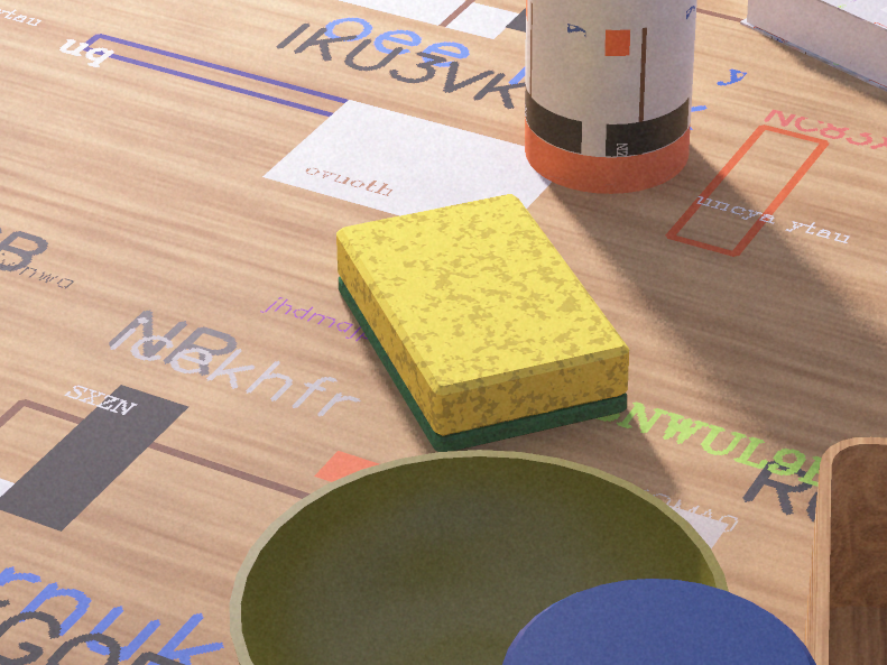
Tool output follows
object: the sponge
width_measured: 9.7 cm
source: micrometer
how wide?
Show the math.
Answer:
Physical size = 9.7 cm (your figure)
So the width is 9.7 cm.
